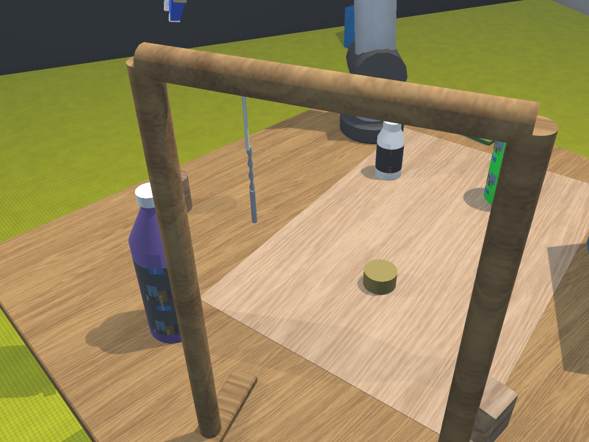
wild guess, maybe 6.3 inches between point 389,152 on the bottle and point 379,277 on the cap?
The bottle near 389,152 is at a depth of 38.3 inches.
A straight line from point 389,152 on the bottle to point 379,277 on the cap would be 10.8 inches long.
